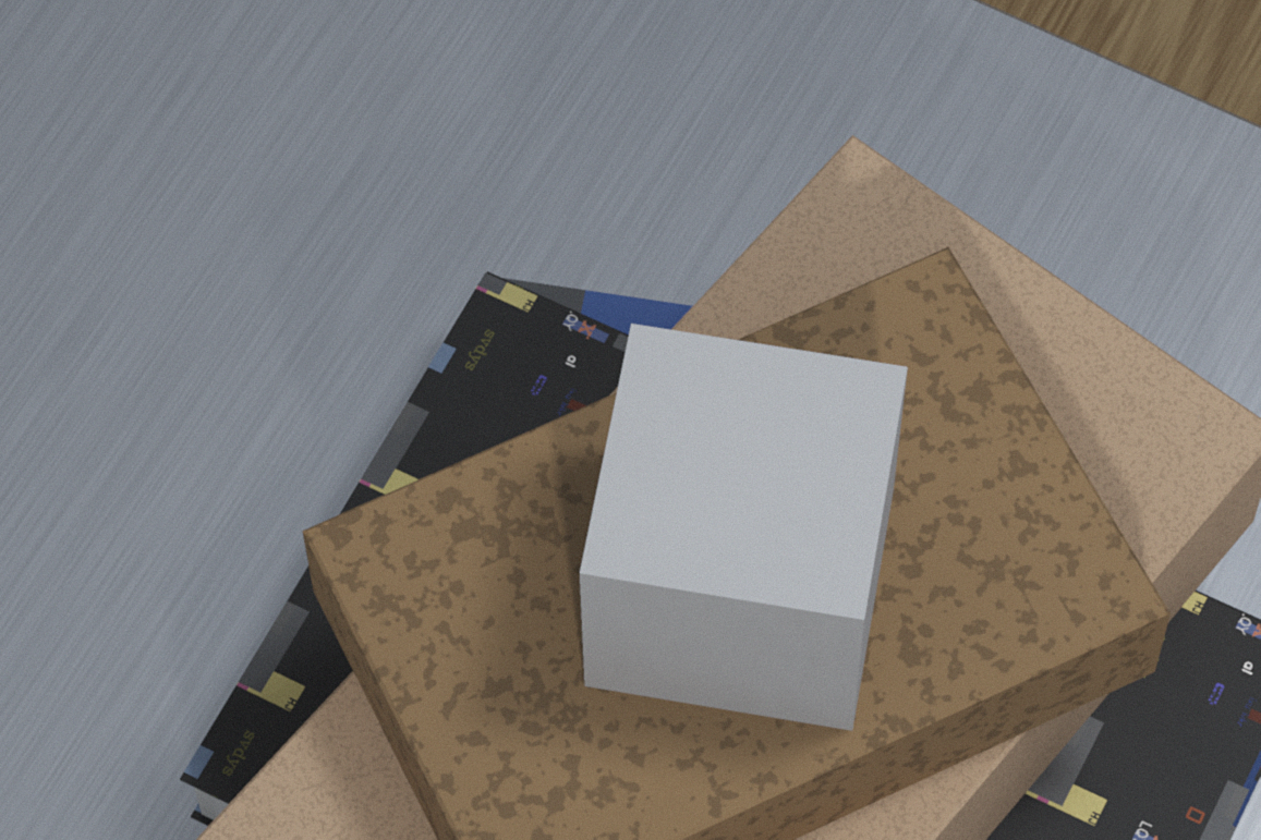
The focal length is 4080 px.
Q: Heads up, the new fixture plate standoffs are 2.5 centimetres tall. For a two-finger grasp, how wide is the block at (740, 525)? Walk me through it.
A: Depth ≈ 74.6 cm
Edges: (594, 501), (883, 549)
Size in pixels = √((883 − 594)² + (549 − 501)²) = 293 px
True size = depth × size in pixels ÷ focal length = 74.6 × 293 ÷ 4080 = 5.4 cm
